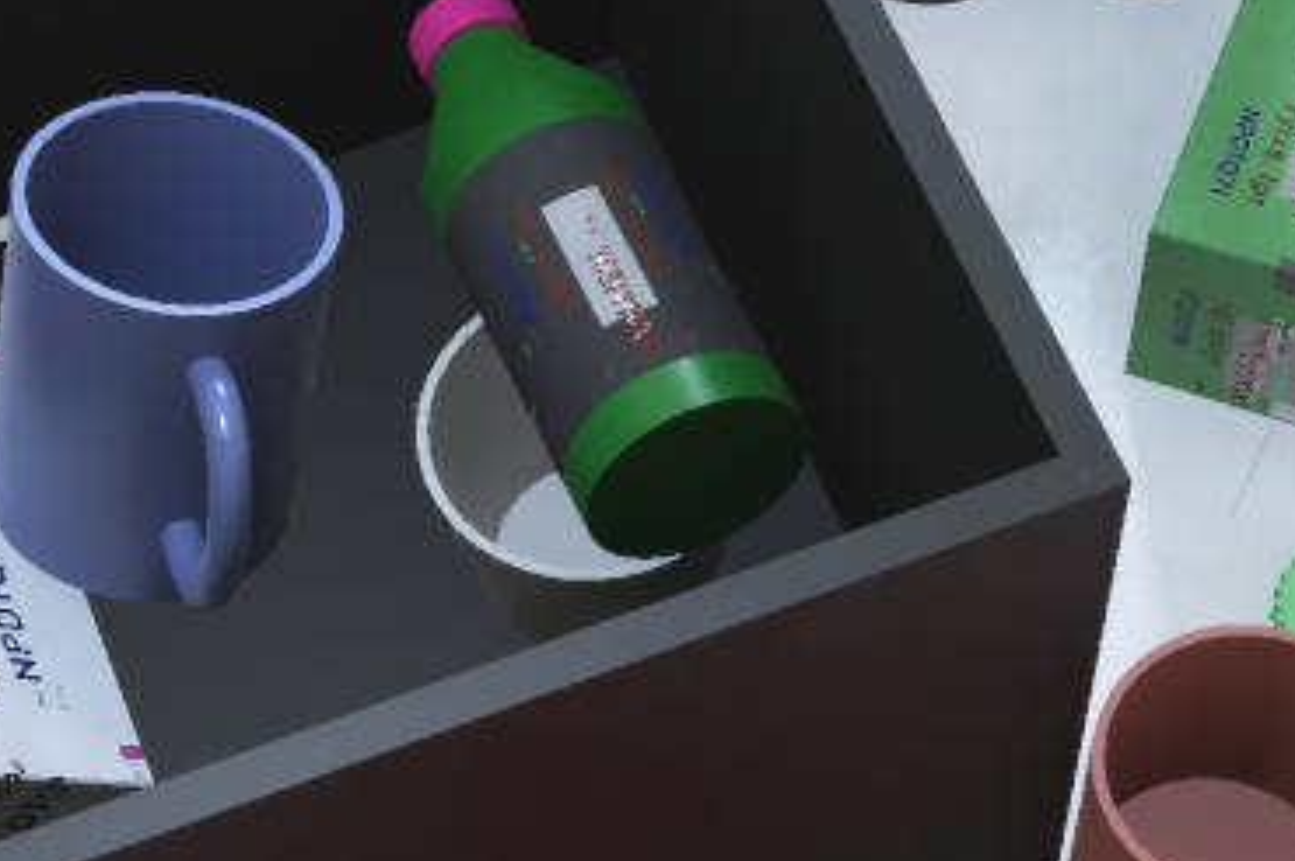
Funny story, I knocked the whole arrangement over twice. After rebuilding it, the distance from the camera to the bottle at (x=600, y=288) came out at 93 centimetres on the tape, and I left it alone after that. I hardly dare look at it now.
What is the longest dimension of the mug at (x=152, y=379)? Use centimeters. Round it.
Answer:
12
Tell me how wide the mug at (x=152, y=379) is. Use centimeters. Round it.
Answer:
7
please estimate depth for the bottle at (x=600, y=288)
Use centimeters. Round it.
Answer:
93
